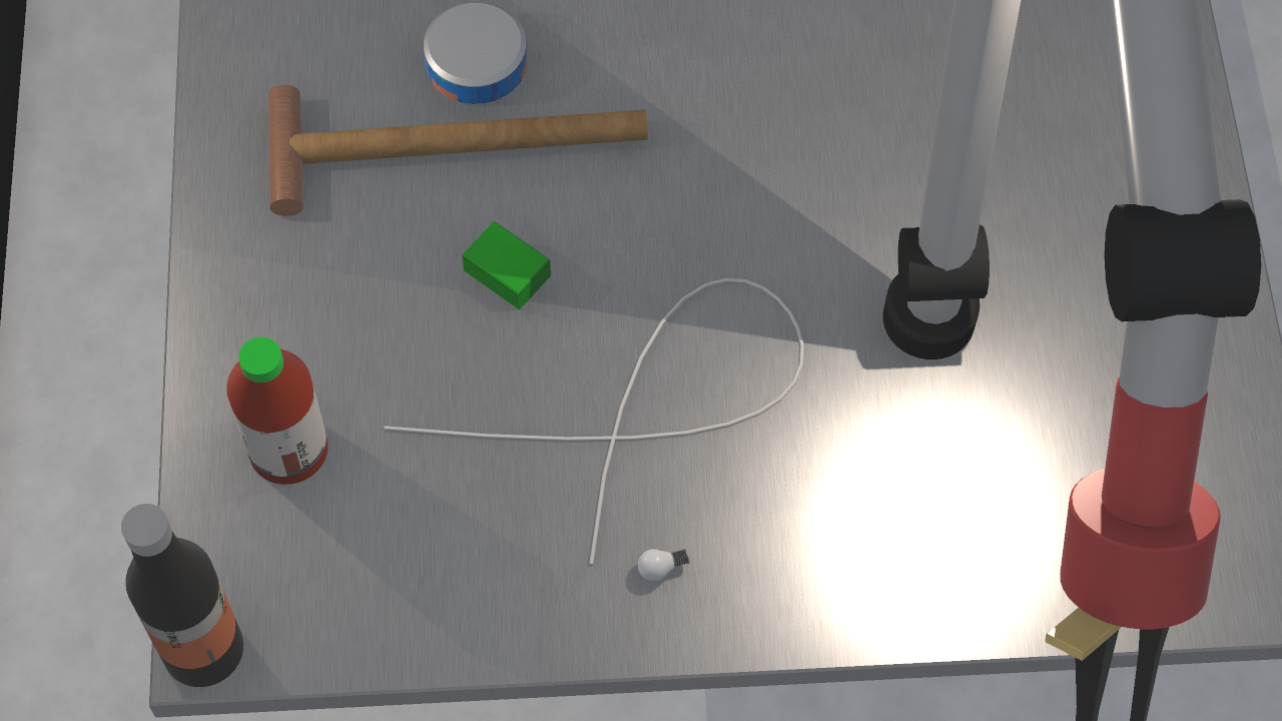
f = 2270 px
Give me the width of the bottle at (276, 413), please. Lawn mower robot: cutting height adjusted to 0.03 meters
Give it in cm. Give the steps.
Distance from the camera ≈ 164.9 cm
Opposite edges: (236, 423), (316, 396)
Apparent size = √((316 − 236)² + (423 − 396)²) = 84 px
Physical size = distance from the camera × apparent size ÷ focal length = 164.9 × 84 ÷ 2270 = 6.1 cm
